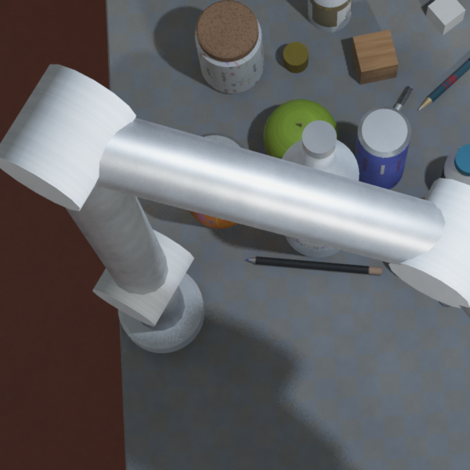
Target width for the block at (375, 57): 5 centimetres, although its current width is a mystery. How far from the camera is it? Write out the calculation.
Real size ≈ 4.5 cm
Edges: (354, 61), (395, 52)
Apparent size = √((395 − 354)² + (61 − 52)²) = 42 px
Focal length ≈ 1470 px
Depth = focal length × real size / apparent size = 1470 × 4.5 / 42 = 157.5 cm
